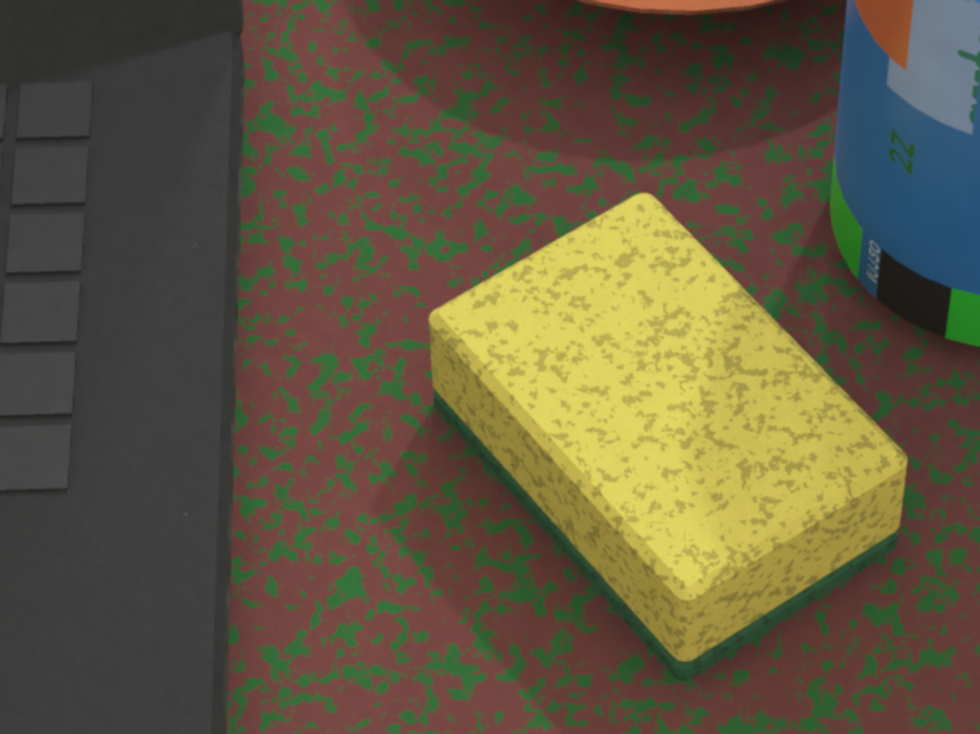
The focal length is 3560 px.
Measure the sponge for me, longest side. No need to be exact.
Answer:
Probably 0.09 meters.
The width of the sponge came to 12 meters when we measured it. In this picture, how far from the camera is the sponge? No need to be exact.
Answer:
Looks like 0.71 meters.
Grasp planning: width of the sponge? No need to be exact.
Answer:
It looks closer to 0.06 meters, so I'd double-check that 12 meters.
